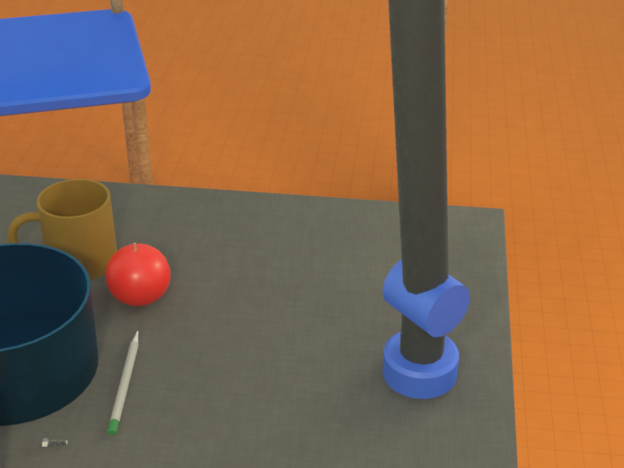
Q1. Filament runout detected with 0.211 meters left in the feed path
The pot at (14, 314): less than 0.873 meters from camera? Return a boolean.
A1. false

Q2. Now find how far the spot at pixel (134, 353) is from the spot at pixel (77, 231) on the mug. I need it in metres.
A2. 0.162 meters

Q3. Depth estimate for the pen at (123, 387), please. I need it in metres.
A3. 1.061 meters

